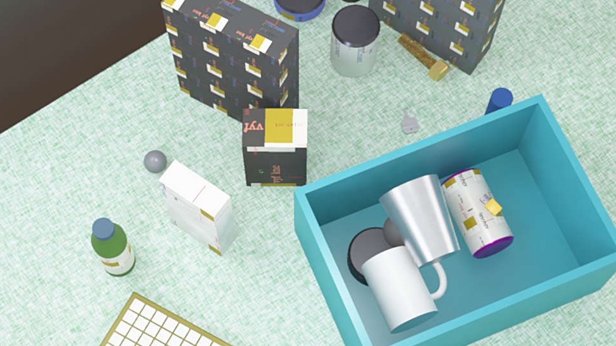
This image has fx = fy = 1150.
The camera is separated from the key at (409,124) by 1.8 meters.
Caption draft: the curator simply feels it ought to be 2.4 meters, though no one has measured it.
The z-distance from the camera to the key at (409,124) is 1.8 meters.
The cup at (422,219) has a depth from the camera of 1.6 meters.
